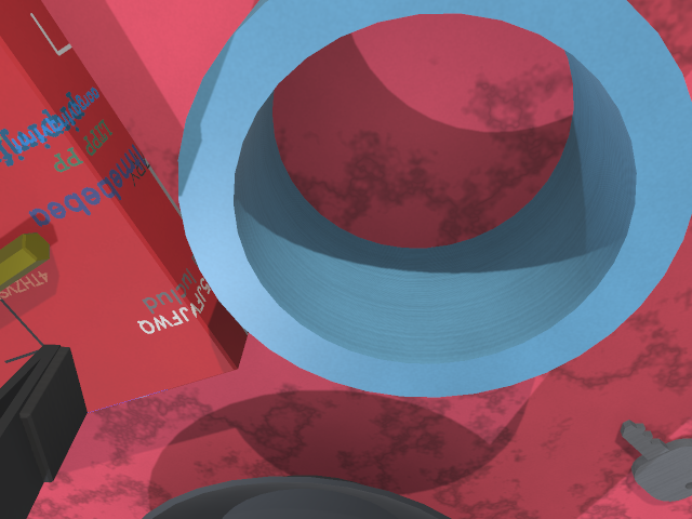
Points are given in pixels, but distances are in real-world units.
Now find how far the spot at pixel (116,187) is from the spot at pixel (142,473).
142 mm

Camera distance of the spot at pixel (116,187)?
153 mm

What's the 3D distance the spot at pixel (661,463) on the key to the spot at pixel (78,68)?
224 mm

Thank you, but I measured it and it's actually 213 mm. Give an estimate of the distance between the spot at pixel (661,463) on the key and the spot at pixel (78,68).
213 mm

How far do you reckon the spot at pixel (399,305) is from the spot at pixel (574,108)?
62 mm

